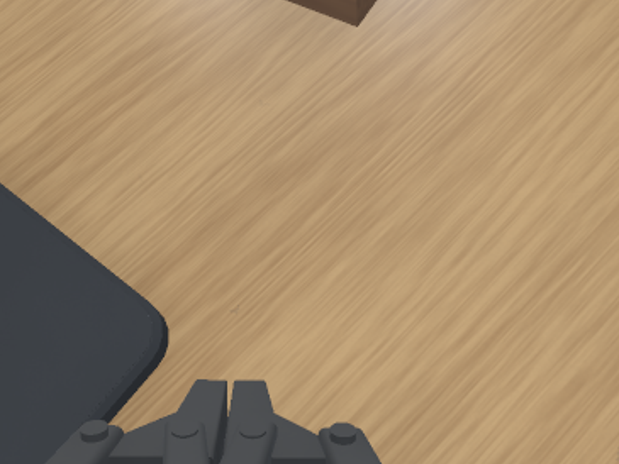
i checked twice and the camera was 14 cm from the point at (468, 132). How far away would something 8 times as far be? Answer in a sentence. It works out to 112 cm.
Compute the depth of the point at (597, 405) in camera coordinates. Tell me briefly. 11.1 cm.
